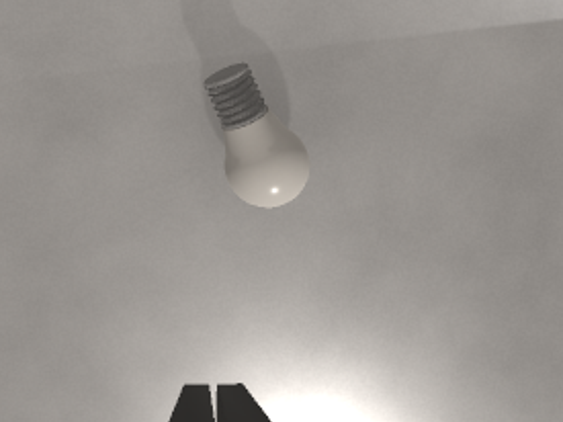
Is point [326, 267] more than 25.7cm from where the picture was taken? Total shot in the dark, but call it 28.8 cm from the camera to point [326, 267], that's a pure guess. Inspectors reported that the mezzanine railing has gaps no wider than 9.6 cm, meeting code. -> nope
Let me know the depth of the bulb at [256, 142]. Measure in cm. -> 18.4cm
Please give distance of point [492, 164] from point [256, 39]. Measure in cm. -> 7cm
